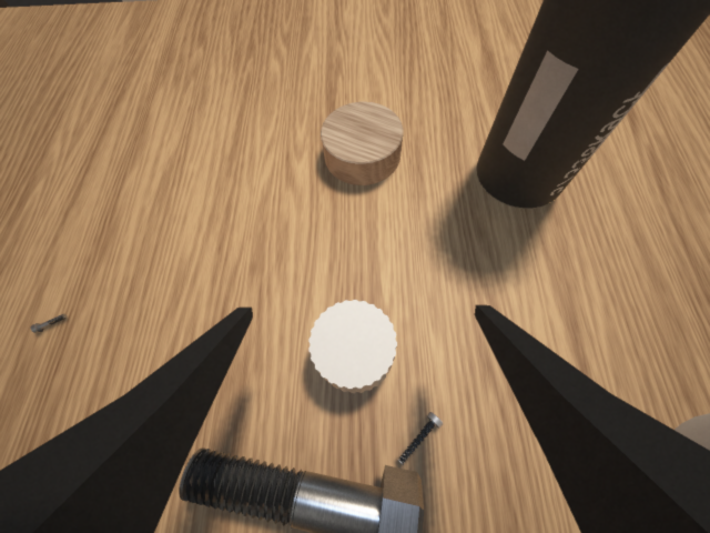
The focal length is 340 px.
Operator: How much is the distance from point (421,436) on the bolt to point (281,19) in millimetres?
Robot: 338
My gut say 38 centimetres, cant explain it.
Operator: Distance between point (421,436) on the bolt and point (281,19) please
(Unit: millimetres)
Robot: 338
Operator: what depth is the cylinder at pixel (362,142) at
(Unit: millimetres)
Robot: 206
